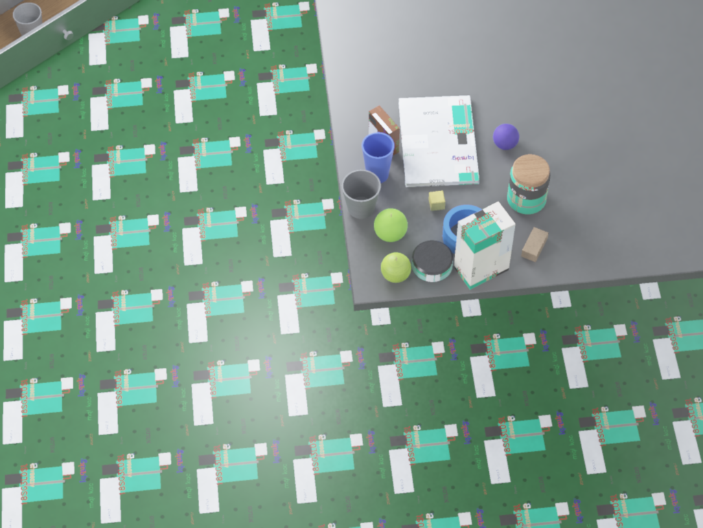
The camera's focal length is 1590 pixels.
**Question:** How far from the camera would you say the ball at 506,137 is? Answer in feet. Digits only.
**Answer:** 11.2

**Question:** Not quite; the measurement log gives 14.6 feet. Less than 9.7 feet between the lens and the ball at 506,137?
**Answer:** no

